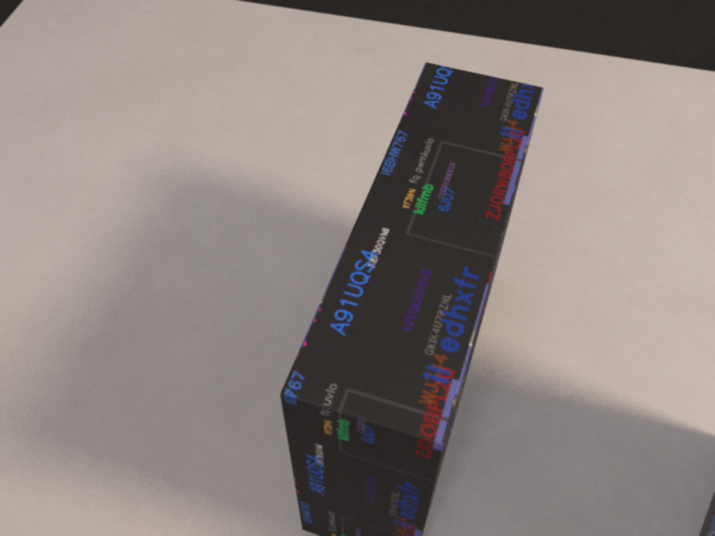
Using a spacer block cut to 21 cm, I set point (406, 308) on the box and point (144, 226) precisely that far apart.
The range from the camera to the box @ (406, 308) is 22 cm.
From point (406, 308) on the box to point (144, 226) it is 21 cm.
